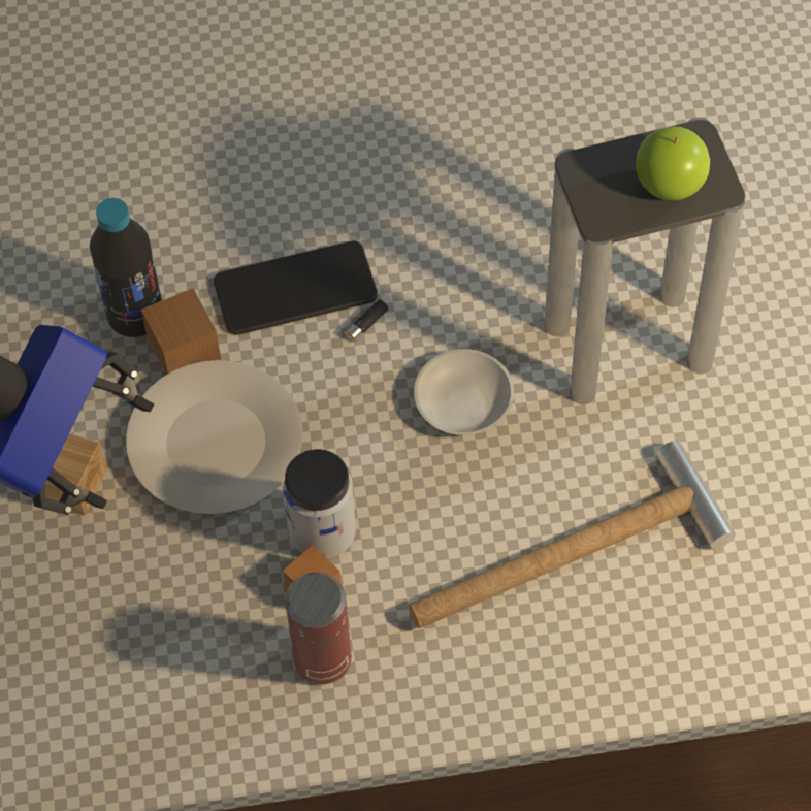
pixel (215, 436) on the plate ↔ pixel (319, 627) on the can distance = 0.31 m
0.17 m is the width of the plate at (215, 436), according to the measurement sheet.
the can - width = 0.05 m
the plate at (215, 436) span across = 0.17 m
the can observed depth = 1.97 m
